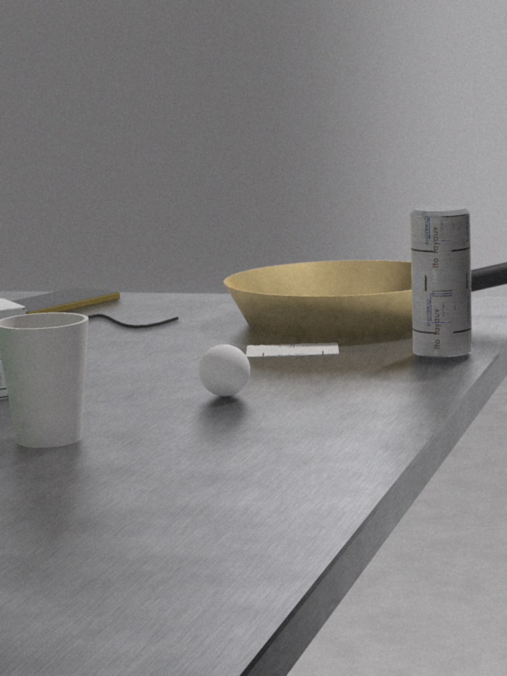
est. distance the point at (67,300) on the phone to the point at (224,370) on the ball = 53.6cm
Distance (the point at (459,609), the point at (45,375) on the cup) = 183.8cm
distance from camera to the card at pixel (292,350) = 158.2cm
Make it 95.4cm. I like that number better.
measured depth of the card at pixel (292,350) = 158.2cm
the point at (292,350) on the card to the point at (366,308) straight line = 8.8cm
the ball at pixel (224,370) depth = 137.9cm
